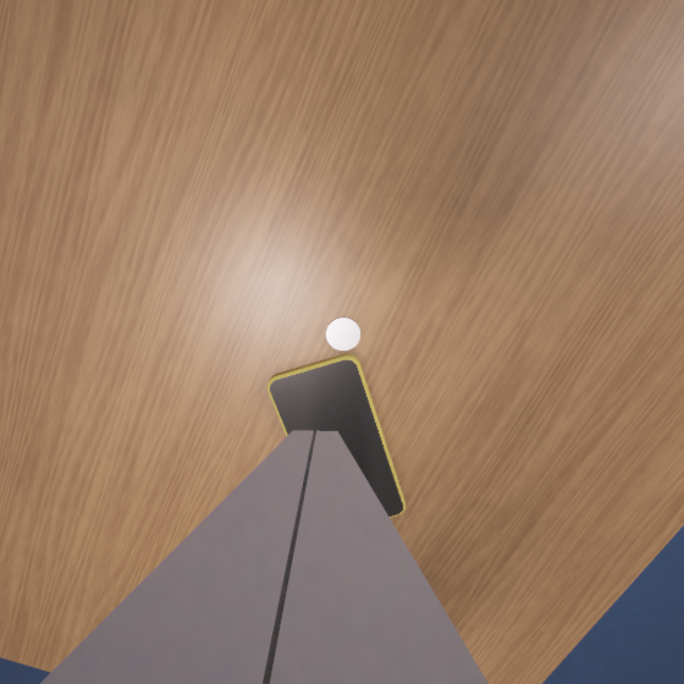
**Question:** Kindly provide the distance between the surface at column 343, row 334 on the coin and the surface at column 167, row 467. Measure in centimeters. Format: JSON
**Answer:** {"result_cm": 17.4}

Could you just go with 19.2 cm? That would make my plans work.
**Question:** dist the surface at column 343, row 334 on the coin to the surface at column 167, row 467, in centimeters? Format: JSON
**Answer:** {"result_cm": 17.4}

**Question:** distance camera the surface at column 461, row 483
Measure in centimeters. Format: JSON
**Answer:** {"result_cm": 34.7}

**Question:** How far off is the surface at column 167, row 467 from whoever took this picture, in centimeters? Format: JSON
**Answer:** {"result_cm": 34.3}

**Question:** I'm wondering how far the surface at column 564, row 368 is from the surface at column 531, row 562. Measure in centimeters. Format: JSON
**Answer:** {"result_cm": 17.7}

